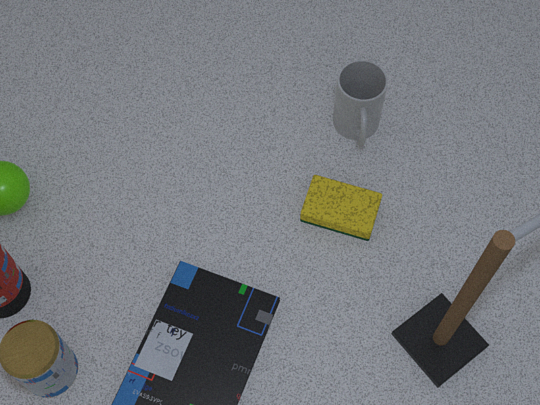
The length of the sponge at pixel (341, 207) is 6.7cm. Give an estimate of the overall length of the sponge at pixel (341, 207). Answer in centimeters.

6.7cm

